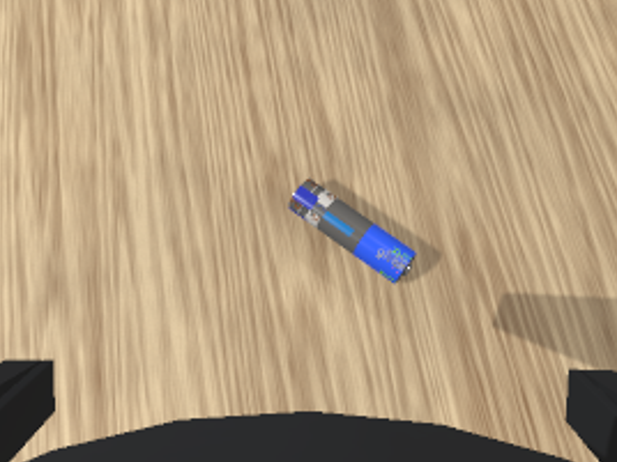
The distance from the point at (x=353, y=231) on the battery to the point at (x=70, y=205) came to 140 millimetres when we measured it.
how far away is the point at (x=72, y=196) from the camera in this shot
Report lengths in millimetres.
337
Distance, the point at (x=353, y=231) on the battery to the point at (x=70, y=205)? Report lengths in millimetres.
140
